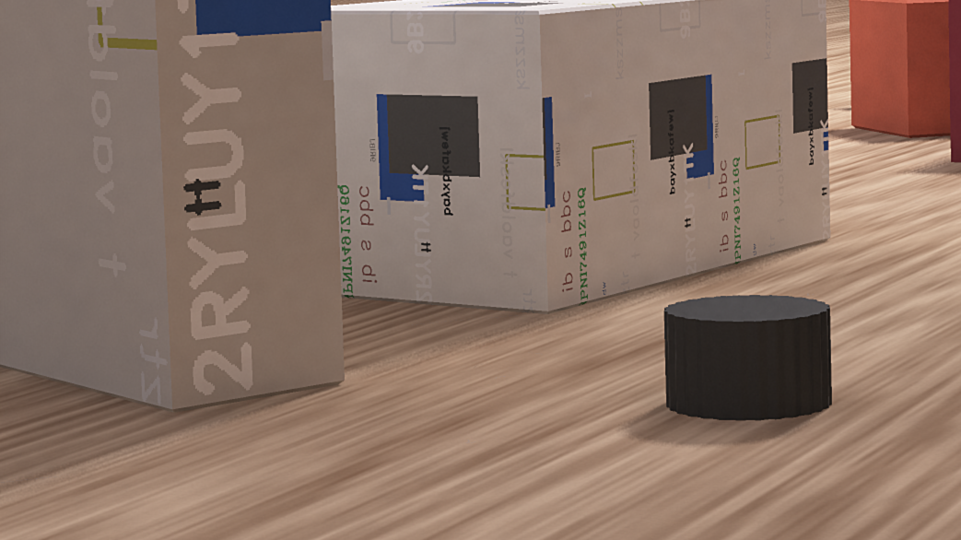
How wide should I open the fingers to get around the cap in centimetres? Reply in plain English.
roughly 2.7 cm
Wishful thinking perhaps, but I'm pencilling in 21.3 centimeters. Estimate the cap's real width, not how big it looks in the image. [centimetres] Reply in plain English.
Just about 2.7 cm.
